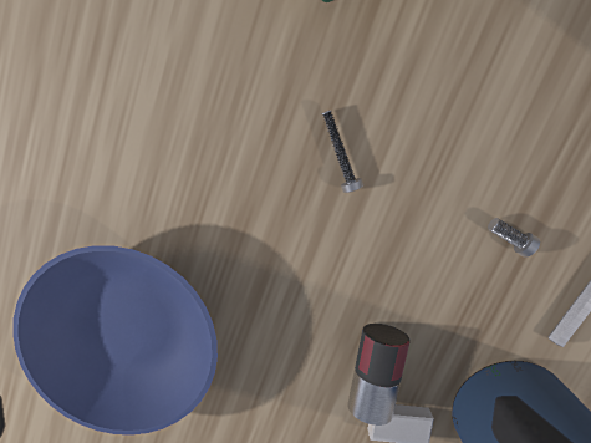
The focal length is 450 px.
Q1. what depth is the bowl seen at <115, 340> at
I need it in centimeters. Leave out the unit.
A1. 26.8

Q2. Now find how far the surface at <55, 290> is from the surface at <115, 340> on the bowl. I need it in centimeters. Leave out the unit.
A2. 4.7

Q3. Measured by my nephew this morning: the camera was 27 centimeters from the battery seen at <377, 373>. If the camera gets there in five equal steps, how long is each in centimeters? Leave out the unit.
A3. 5.4

